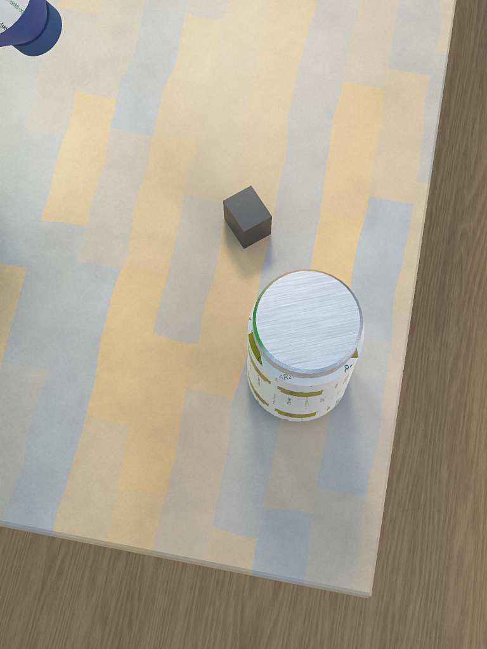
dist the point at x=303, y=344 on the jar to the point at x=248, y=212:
16.4 cm
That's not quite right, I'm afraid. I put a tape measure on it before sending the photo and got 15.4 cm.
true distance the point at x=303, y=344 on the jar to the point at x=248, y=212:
15.4 cm
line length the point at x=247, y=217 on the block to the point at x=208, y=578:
65.8 cm
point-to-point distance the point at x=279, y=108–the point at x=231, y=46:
6.6 cm
